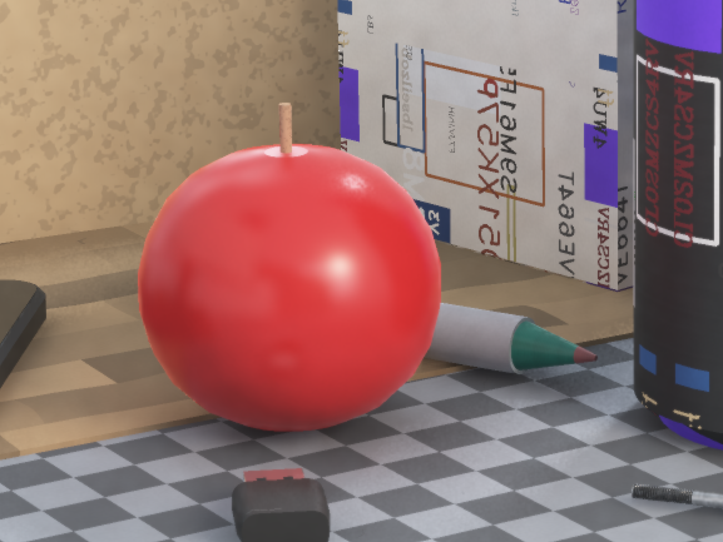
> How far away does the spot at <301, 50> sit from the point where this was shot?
roughly 929 mm
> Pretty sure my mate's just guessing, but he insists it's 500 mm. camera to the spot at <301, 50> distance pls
roughly 929 mm
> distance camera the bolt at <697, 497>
roughly 715 mm
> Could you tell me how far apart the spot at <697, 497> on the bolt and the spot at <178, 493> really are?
roughly 104 mm
